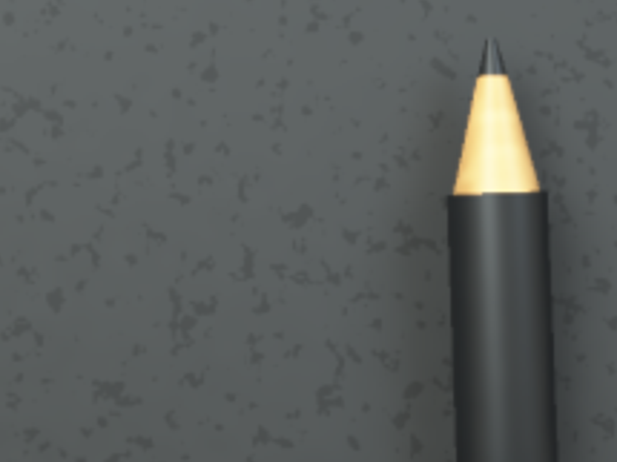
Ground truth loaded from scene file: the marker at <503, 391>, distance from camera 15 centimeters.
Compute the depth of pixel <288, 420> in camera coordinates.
15.8 centimeters
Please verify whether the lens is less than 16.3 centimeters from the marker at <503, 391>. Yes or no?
yes
